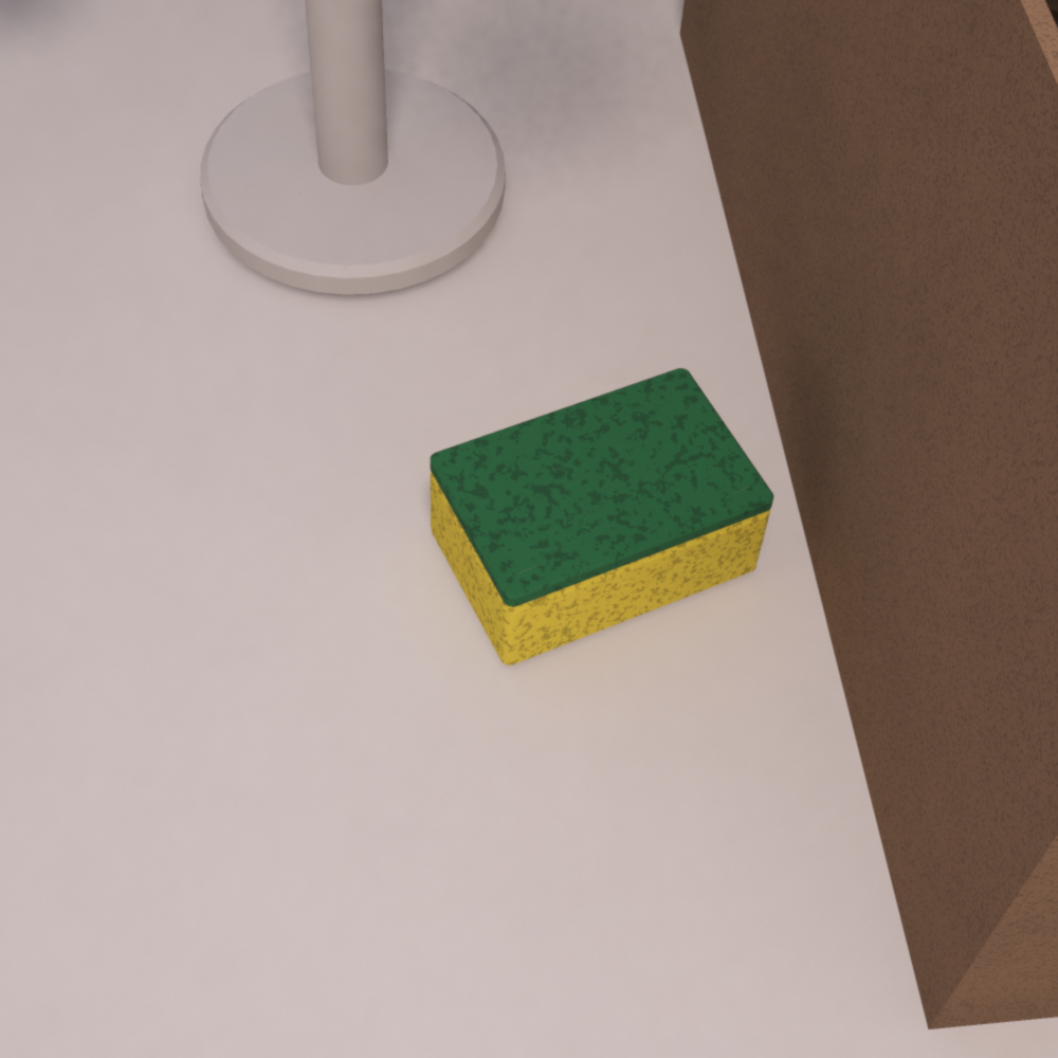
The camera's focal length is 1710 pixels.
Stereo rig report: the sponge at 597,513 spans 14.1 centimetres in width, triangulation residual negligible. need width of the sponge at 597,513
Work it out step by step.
Physical span = 14.1 cm (from the question)
So the width is 14.1 cm.
